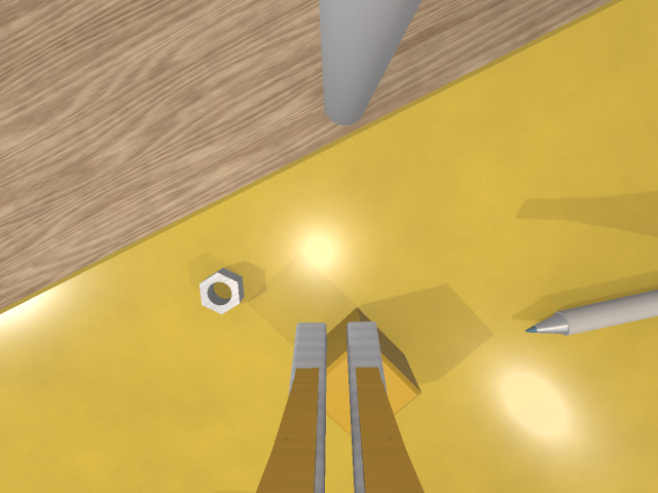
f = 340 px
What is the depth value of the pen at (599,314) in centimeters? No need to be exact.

15 cm.

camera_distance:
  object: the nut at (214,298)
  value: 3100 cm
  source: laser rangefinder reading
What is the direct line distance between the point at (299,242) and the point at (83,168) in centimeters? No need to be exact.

82 cm.

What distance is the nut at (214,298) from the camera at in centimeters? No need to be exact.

About 15 cm, going by the photo. Is 3100 cm a typo?

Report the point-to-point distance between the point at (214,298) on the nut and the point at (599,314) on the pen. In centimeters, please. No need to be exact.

16 cm.

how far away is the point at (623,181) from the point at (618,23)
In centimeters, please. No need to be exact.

6 cm.

